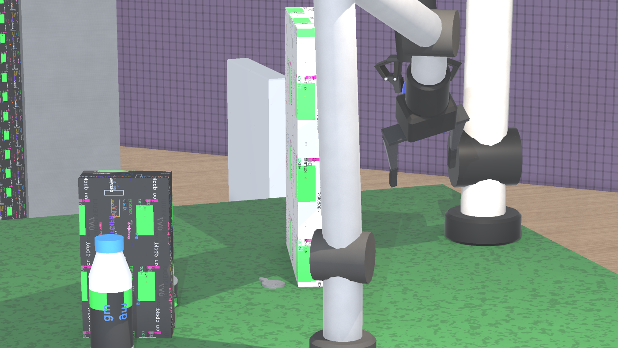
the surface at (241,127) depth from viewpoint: 5.18 m
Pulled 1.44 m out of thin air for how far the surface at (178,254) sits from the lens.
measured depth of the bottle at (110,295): 1.85 m
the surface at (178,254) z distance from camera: 2.31 m
